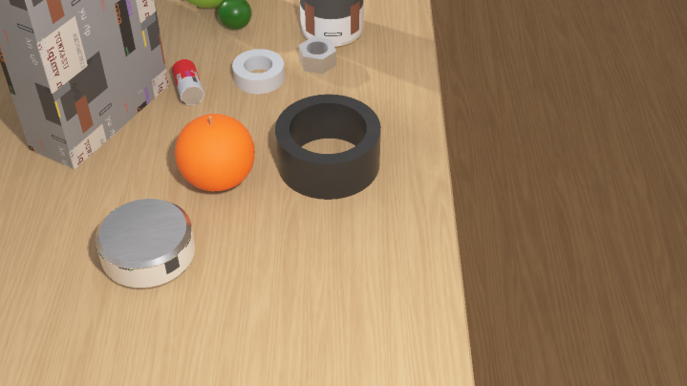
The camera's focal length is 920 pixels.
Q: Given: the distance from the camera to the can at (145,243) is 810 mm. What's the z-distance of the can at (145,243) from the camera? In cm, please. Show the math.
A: Depth ≈ 81.0 cm (your figure)
So the depth is 81.0 cm.
